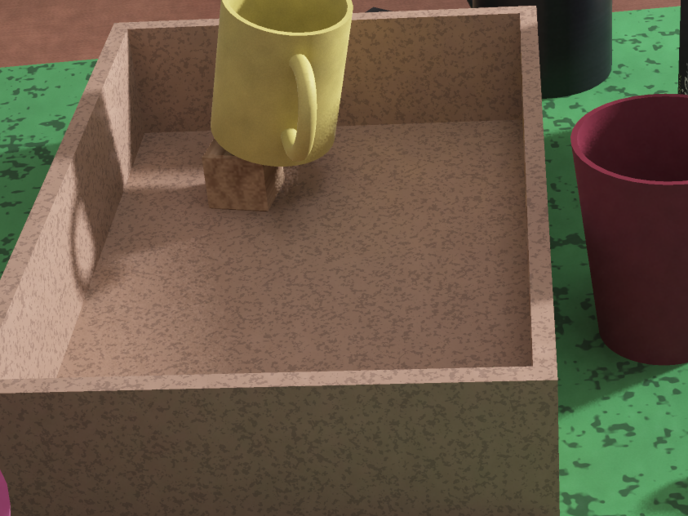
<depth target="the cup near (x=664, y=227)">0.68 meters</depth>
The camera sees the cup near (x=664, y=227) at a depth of 0.68 meters.
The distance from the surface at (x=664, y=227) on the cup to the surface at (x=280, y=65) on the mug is 0.218 meters.
